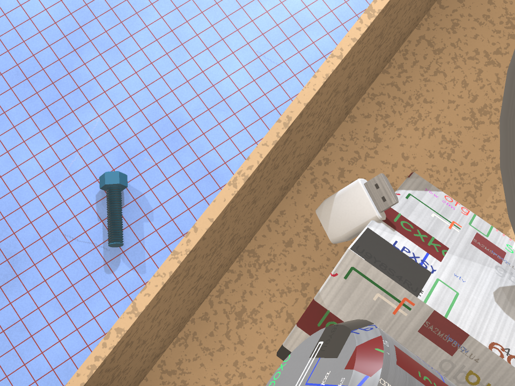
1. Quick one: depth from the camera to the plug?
38.9 centimeters
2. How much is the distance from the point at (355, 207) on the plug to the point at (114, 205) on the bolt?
14 centimeters
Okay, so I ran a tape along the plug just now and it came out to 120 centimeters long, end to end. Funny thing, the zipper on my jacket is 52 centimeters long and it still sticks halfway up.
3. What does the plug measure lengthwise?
About 3.4 centimeters, going by the photo. Is 120 centimeters a typo?
